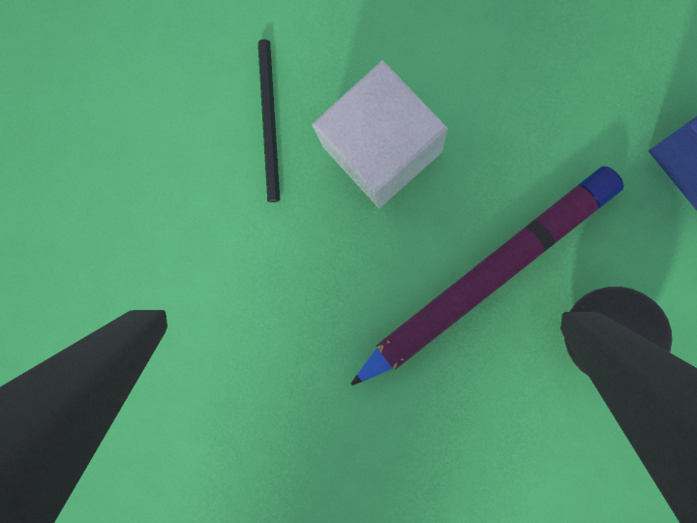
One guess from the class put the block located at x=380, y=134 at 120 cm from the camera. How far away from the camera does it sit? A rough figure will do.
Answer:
approx. 23 cm
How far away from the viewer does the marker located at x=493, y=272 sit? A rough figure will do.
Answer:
approx. 25 cm
